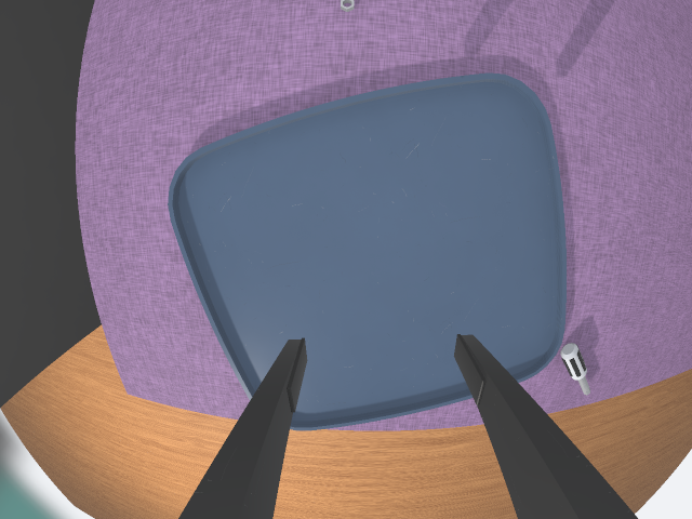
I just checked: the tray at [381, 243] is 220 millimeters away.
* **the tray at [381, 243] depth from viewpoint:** 220 millimeters
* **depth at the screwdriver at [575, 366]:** 228 millimeters
